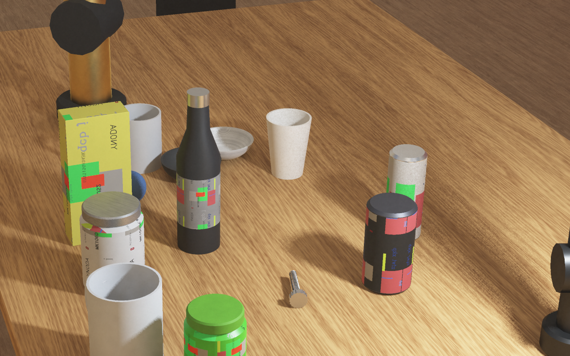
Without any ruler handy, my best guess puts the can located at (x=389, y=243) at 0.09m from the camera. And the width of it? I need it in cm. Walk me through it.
Depth ≈ 153.9 cm
Opposite edges: (364, 241), (414, 246)
Size in the image = sqrt((414 - 364)^2 + (246 - 241)^2) = 50 px
Focal length ≈ 1190 px
Real size = depth * size in the image / focal length = 153.9 * 50 / 1190 = 6.5 cm
